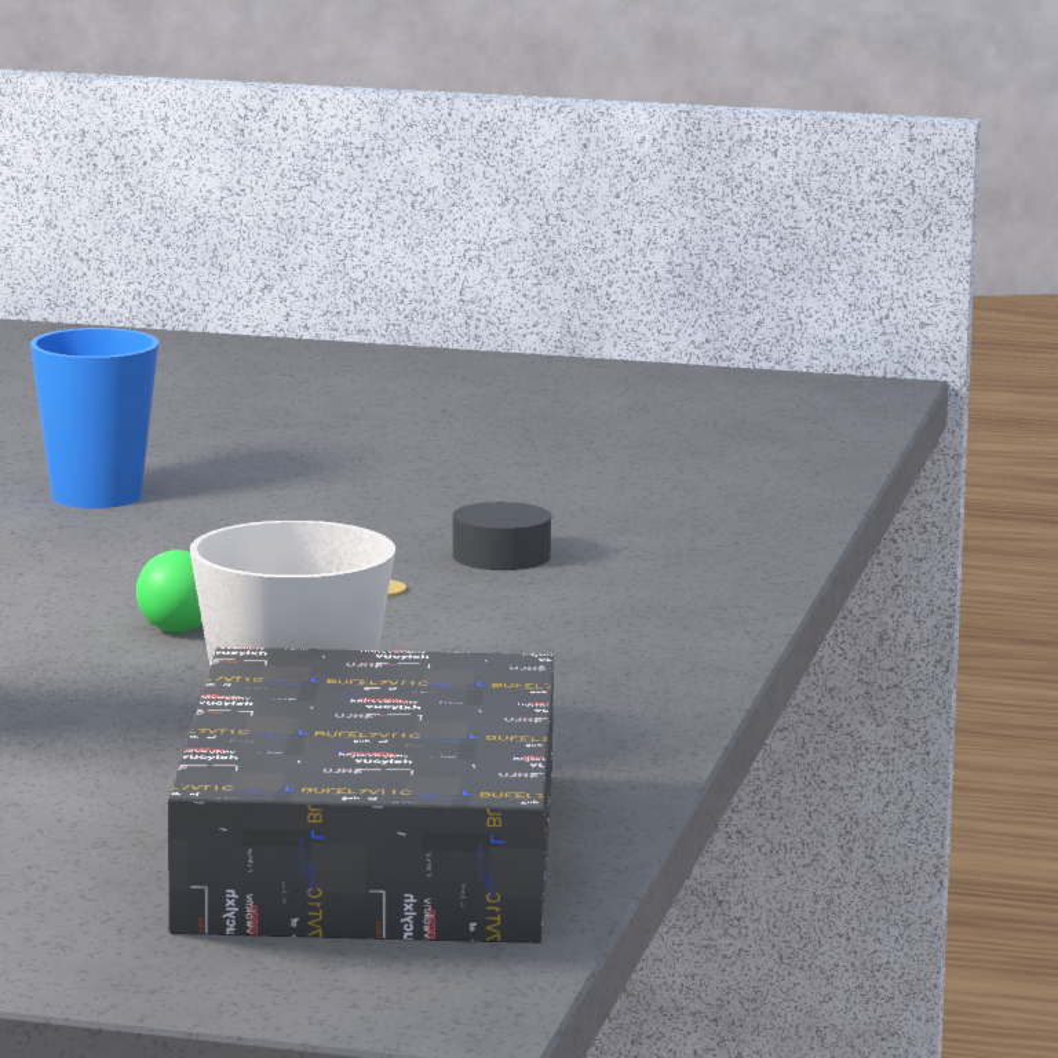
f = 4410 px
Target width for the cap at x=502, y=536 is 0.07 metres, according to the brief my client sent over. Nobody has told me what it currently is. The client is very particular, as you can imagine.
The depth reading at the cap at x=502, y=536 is 2.24 metres.
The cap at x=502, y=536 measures 0.05 metres across.
